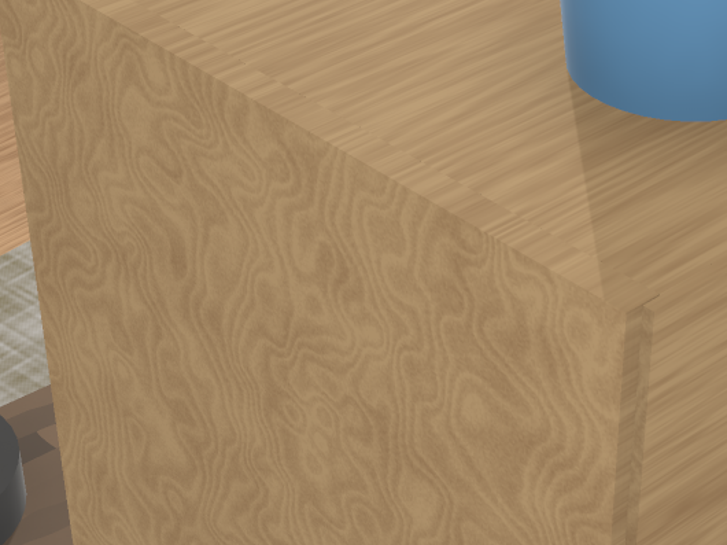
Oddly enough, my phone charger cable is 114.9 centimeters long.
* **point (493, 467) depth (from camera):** 51 centimeters
